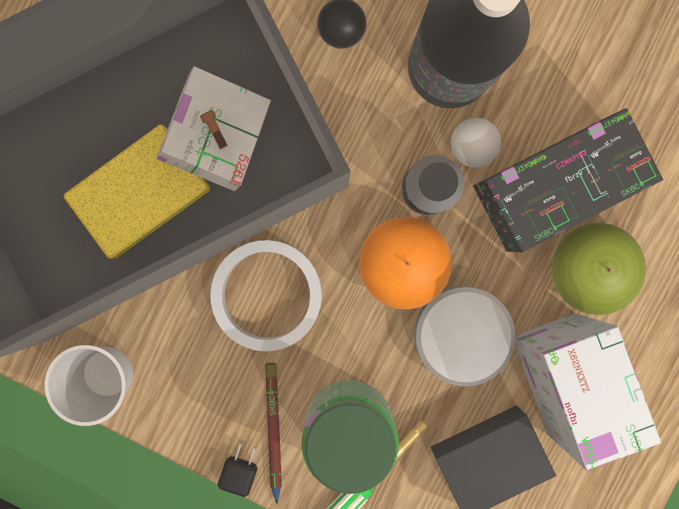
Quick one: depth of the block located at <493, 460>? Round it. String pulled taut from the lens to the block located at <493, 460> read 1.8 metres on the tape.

I'll go with the given 1.8 metres.

